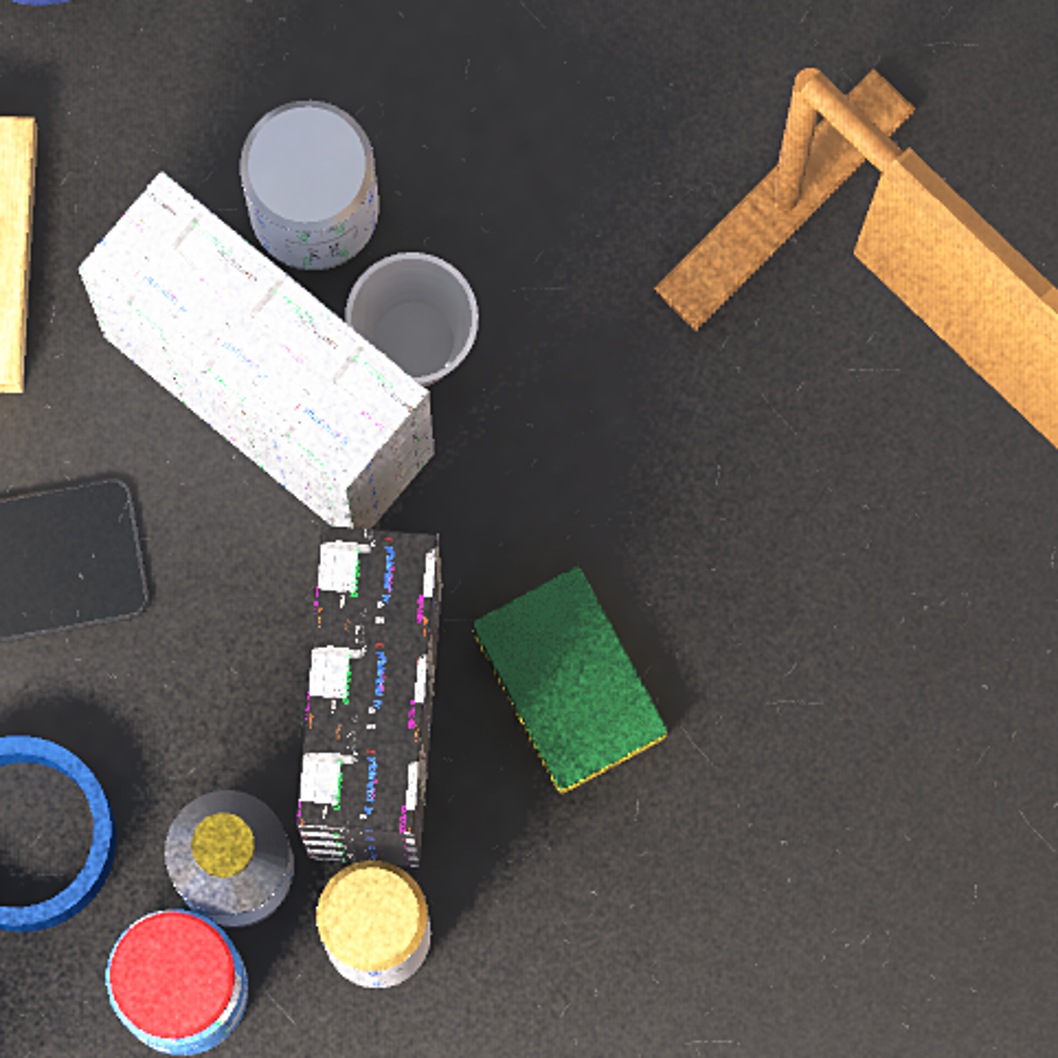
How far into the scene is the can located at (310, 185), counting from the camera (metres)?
Approx. 3.35 meters.

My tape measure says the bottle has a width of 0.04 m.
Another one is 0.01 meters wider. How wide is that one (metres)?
0.05 meters.

